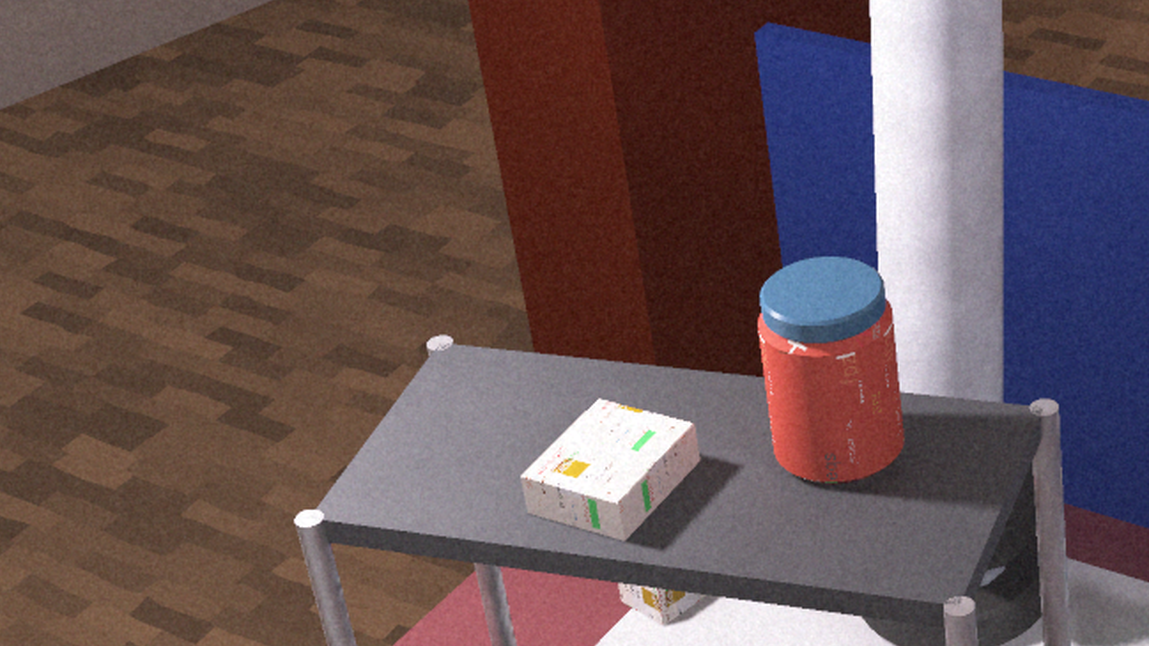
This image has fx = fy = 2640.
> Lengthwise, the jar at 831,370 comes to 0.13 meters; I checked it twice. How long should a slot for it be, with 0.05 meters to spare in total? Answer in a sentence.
That would be 0.18 meters.
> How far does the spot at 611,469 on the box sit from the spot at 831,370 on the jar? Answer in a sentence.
I get 0.14 meters.
